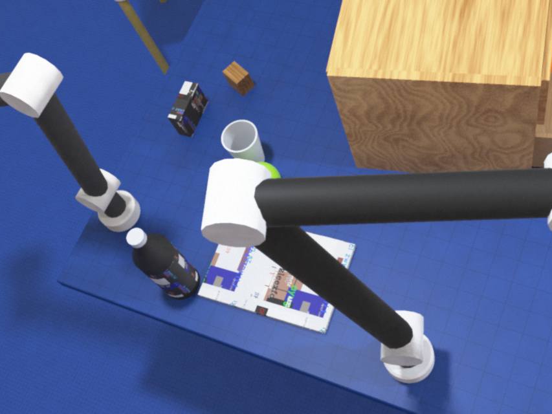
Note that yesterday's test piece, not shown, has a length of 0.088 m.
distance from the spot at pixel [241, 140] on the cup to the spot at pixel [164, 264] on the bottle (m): 0.327
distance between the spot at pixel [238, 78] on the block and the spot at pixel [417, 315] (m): 0.65
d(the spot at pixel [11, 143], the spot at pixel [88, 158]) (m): 1.453
